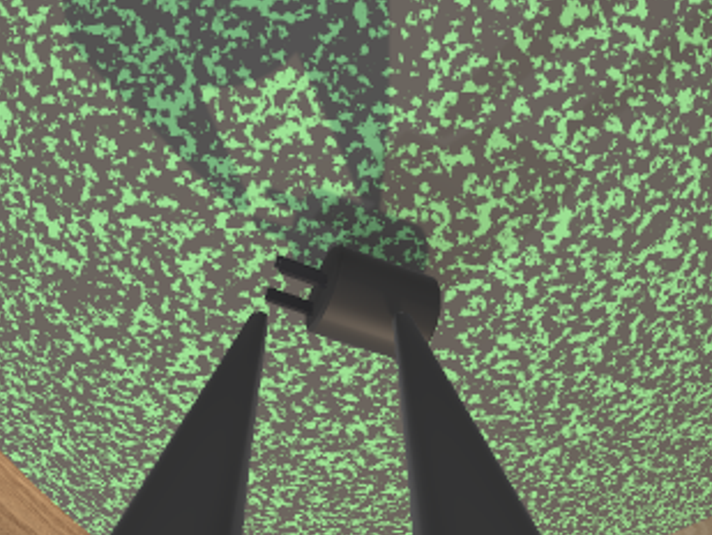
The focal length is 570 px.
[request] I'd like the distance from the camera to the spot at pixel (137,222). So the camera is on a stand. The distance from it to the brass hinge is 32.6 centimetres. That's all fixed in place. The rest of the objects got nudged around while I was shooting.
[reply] 19.8 centimetres.
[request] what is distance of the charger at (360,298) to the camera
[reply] 18.1 centimetres.
